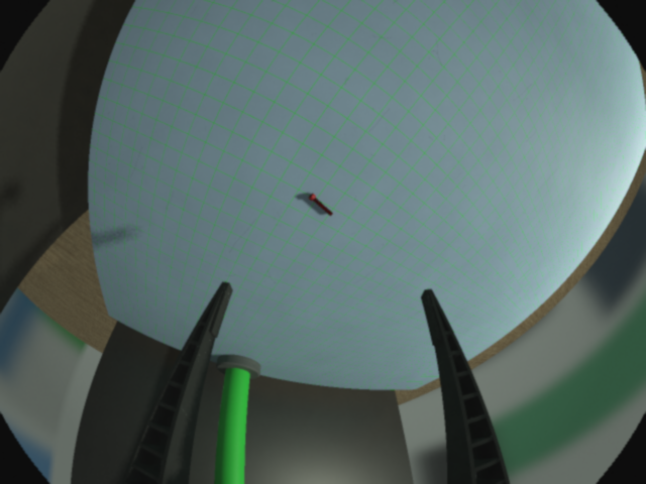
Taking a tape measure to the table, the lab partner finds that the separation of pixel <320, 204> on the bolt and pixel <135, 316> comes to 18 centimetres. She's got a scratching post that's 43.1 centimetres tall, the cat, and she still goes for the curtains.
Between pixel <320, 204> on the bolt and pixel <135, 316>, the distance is 18 centimetres.
